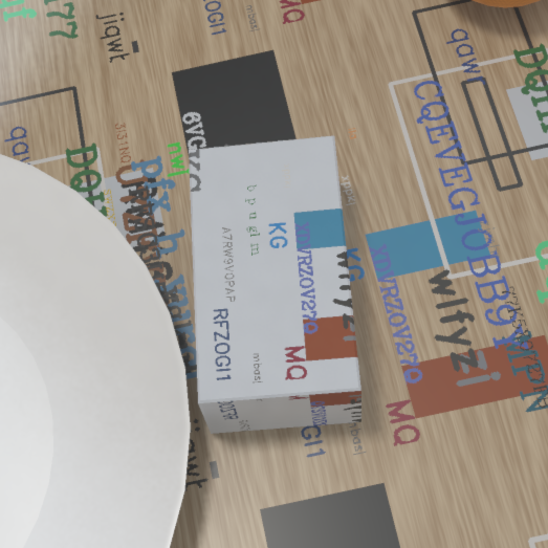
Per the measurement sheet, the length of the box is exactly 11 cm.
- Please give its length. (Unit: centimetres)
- 11 cm
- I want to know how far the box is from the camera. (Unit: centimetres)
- About 42 cm
